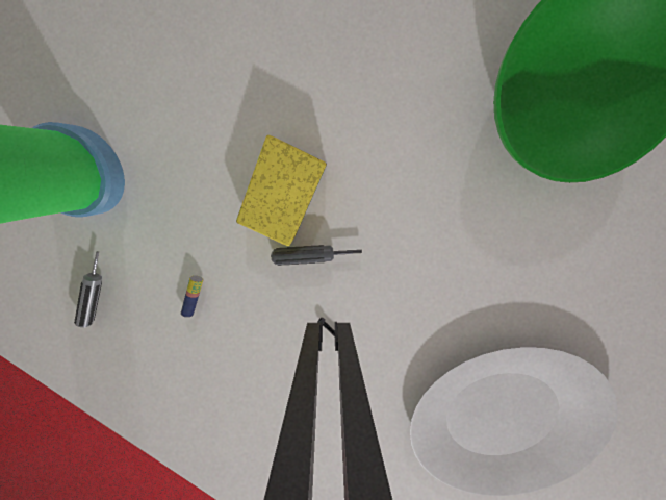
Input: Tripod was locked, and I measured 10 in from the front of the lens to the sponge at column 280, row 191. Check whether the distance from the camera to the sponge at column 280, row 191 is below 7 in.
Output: nope
